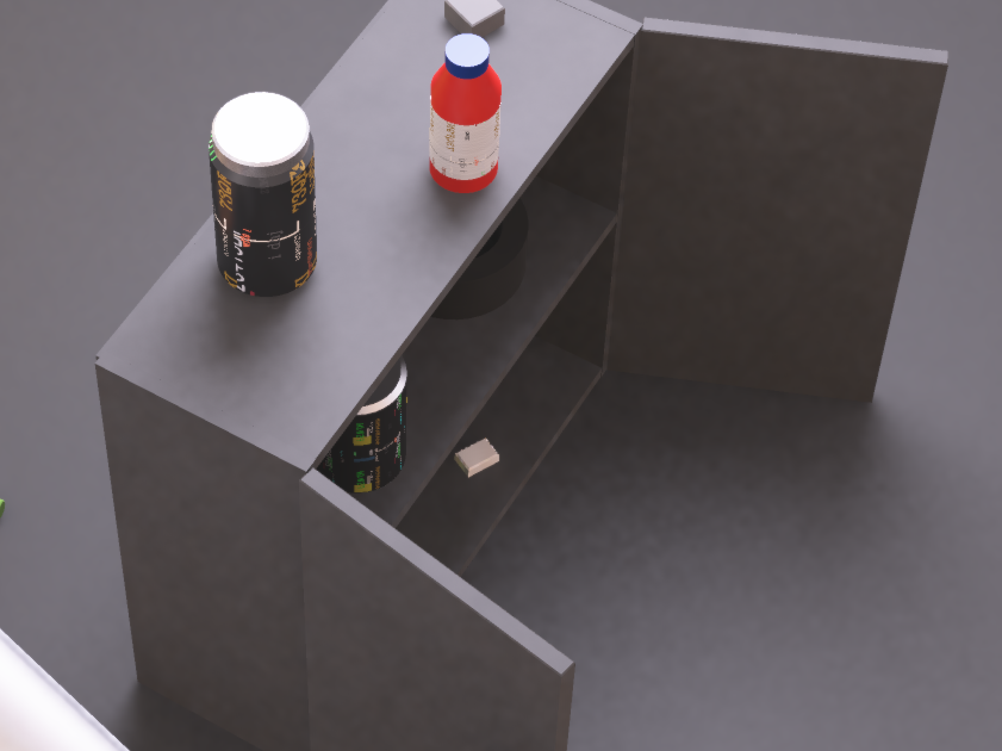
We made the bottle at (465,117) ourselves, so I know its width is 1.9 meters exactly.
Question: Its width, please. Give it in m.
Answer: I think there's been a mix-up: it looks like 0.05 meters, not 1.9 meters.

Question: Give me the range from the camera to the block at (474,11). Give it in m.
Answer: around 2.21 meters

